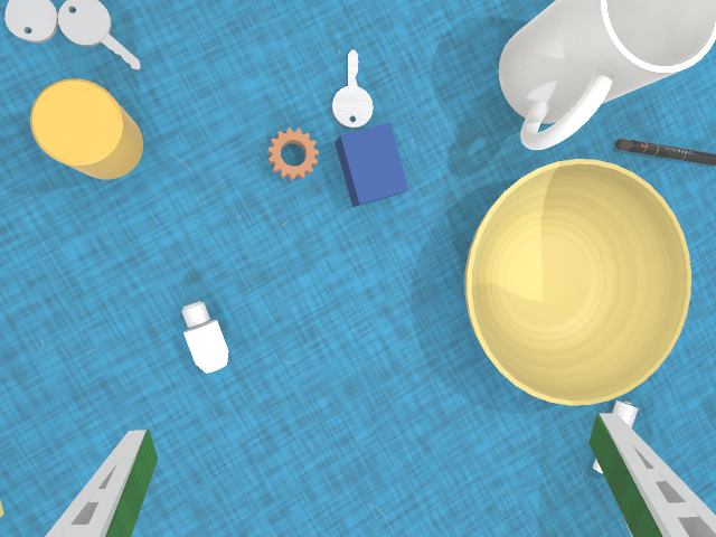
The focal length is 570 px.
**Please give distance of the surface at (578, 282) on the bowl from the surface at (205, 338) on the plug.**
About 246 millimetres

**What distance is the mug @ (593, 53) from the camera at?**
About 285 millimetres

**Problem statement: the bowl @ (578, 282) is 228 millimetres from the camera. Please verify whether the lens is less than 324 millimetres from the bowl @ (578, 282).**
Yes

